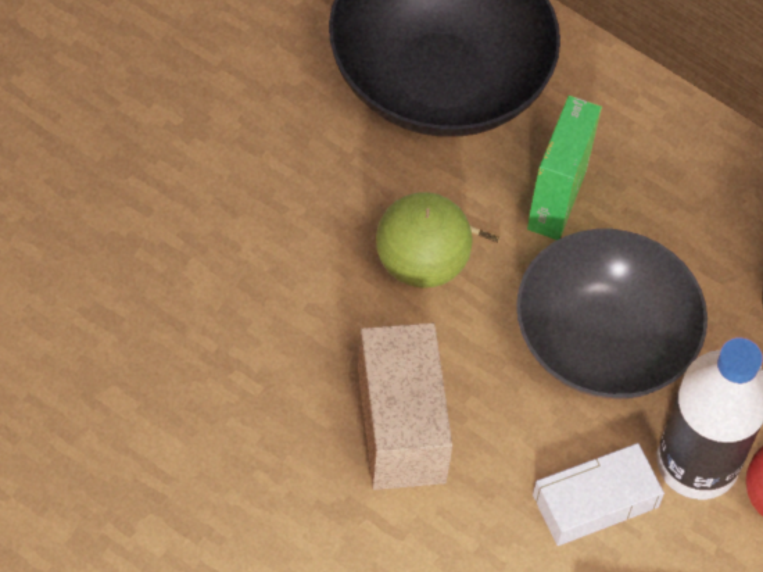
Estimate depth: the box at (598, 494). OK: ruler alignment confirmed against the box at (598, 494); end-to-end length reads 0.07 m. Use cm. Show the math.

Physical size ≈ 7.0 cm, as given
Edge pixels: (543, 514), (652, 473)
Size in pixels = √((652 - 543)² + (514 - 473)²) = 116 px
Focal length ≈ 2140 px
Depth = focal length · physical size / size in pixels = 2140 · 7.0 / 116 = 129.1 cm
